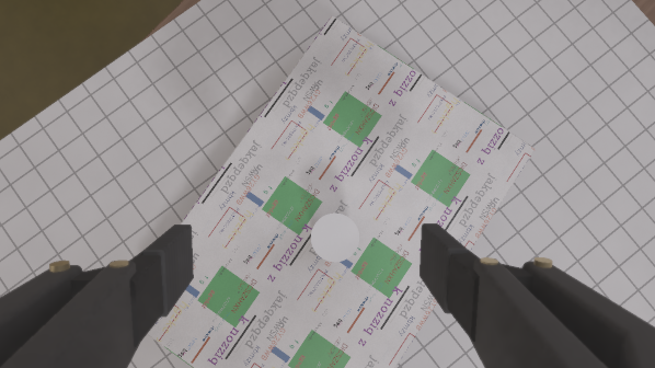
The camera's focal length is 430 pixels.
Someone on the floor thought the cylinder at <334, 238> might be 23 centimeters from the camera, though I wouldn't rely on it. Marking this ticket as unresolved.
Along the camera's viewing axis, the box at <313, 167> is 26 centimeters out.
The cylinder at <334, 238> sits 20 centimeters from the camera.
